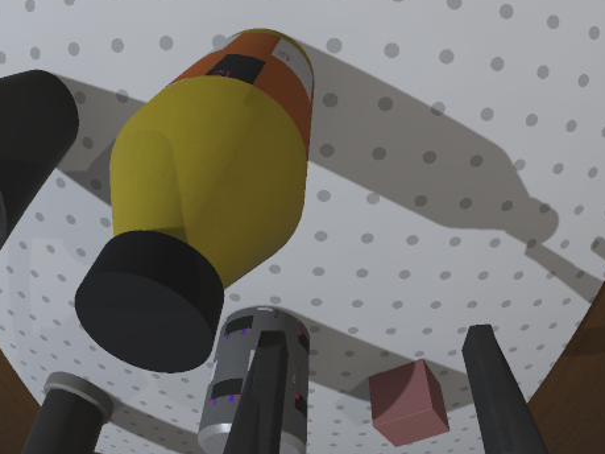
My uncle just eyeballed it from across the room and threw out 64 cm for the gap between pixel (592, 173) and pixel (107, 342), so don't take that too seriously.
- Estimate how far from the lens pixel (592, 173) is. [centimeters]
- 24.3 cm
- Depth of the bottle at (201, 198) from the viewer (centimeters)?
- 9.1 cm
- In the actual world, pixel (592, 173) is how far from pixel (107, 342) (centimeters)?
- 30 cm
